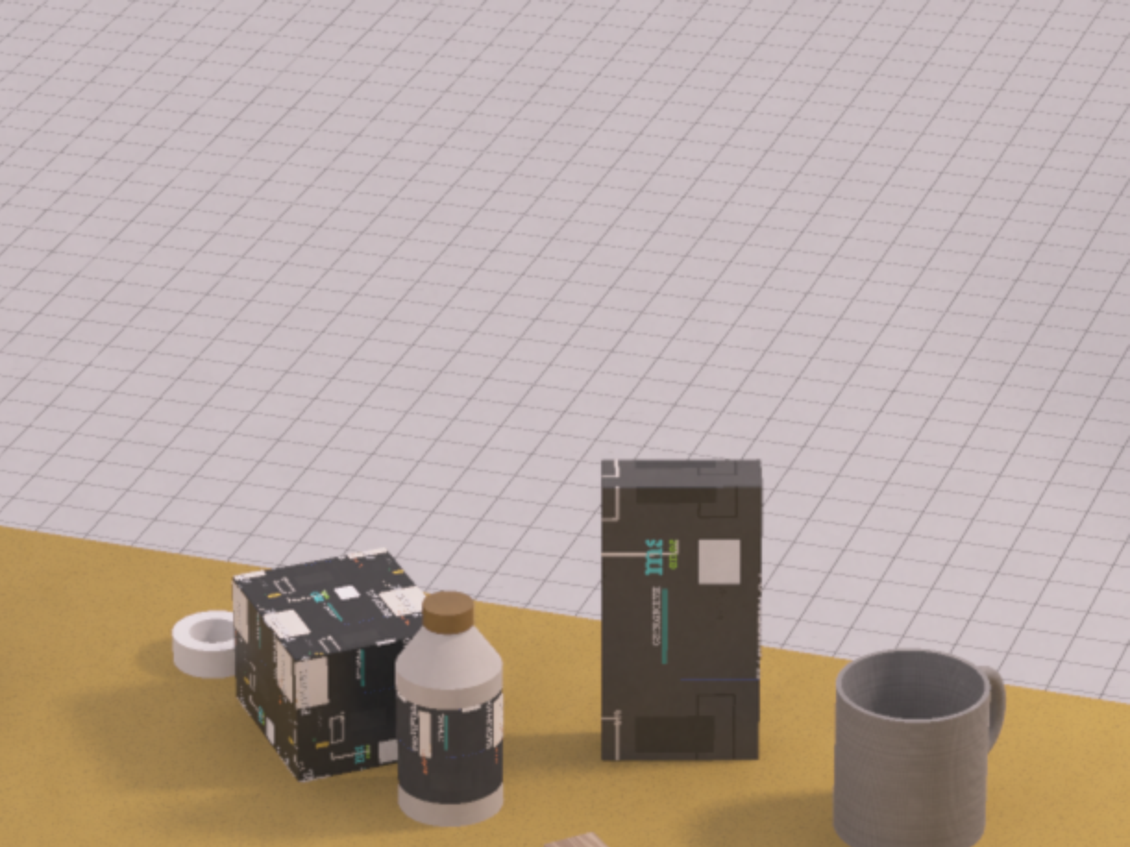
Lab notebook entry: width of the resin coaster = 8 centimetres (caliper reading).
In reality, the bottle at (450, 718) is 6 centimetres wide.
